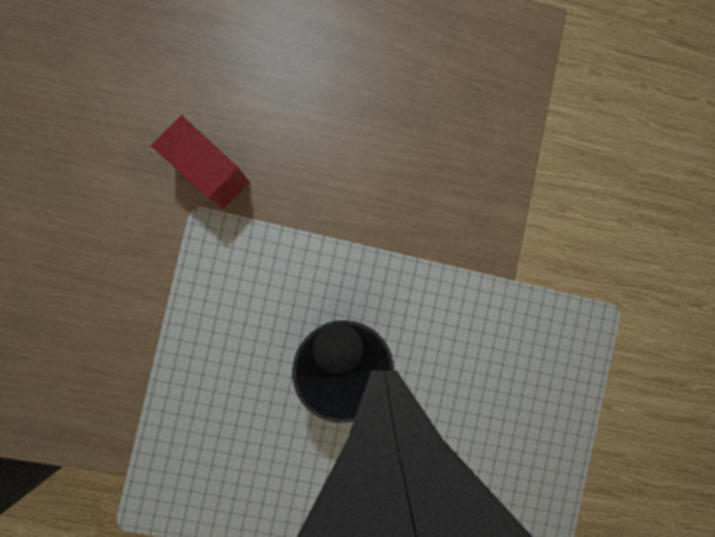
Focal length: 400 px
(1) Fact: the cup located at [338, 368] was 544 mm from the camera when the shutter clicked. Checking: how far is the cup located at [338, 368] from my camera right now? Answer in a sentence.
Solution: The distance between the lens and the cup located at [338, 368] is 544 mm.
